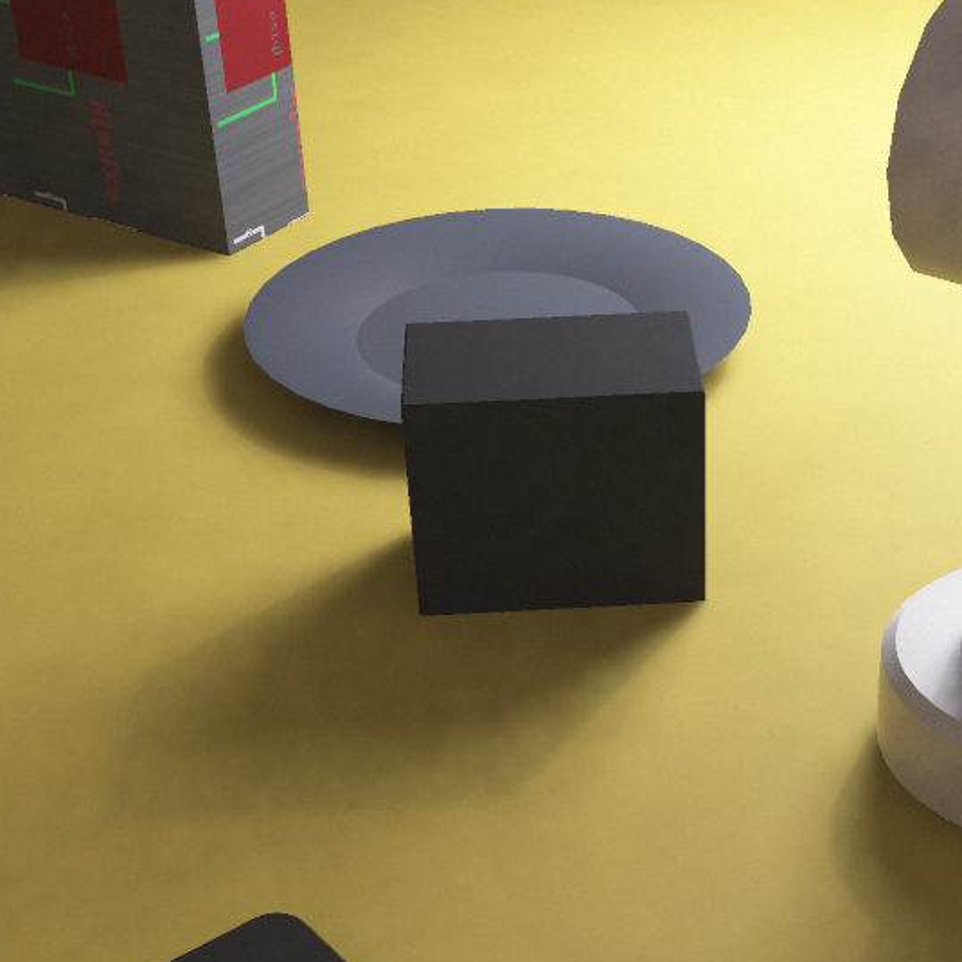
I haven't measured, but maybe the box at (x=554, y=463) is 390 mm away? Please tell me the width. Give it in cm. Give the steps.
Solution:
Depth ≈ 64.5 cm
Edge pixels: (407, 470), (703, 456)
Apparent size = sqrt((703 - 407)^2 + (470 - 456)^2) = 296 px
Focal length ≈ 2090 px
True size = depth * apparent size / focal length = 64.5 * 296 / 2090 = 9.1 cm
